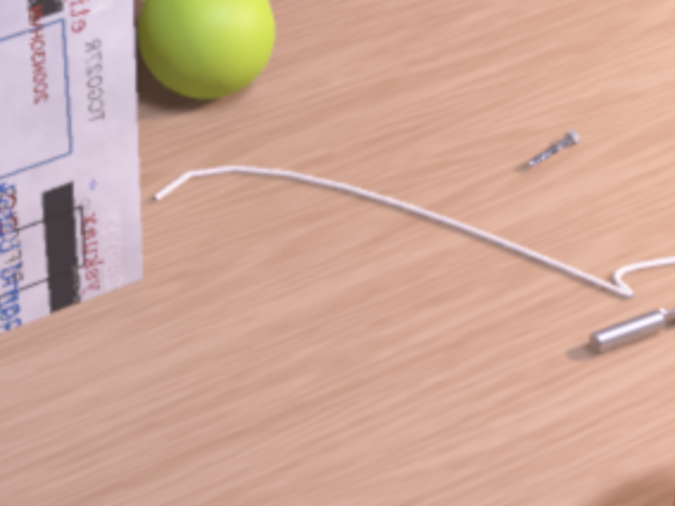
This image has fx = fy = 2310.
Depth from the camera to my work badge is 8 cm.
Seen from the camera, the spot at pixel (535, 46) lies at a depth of 138 cm.
